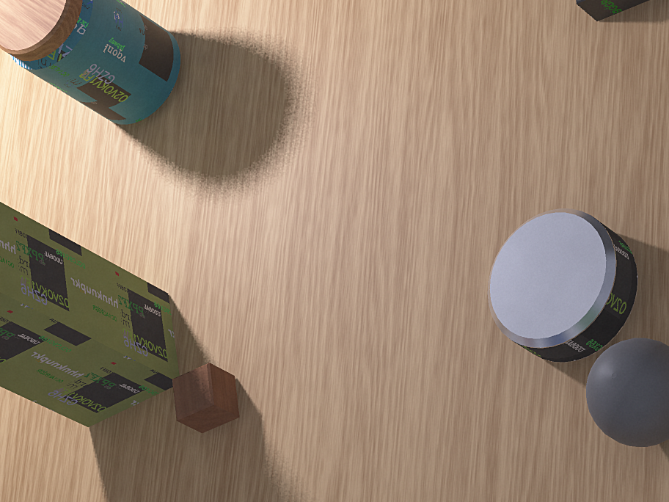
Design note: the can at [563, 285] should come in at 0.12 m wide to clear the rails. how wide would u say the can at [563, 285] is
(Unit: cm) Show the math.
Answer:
Depth: about 153.0 cm
Opposite edges: (504, 243), (621, 329)
Size in the image = sqrt((621 - 504)^2 + (329 - 243)^2) = 145 px
Focal length: about 2660 px
Actual size = depth * size in the image / focal length = 153.0 * 145 / 2660 = 8.3 cm
